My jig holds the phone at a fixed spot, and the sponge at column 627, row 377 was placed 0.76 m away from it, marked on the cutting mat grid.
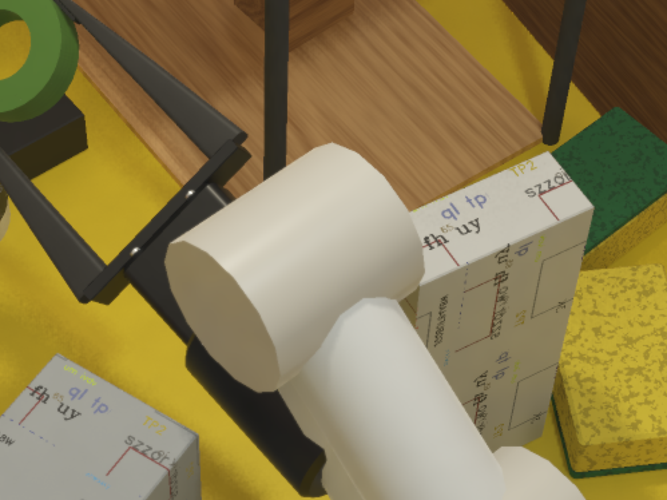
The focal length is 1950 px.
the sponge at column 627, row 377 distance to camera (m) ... 0.76
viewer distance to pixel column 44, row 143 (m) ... 0.834
